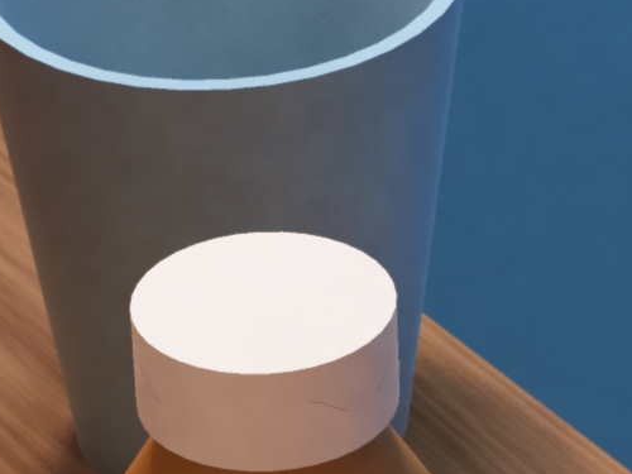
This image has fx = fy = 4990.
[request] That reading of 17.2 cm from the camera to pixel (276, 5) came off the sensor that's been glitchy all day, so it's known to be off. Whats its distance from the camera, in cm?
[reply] 84.4 cm
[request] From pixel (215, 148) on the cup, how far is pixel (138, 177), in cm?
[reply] 1.4 cm
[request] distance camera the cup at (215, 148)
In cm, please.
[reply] 77.7 cm
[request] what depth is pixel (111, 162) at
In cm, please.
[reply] 78.3 cm
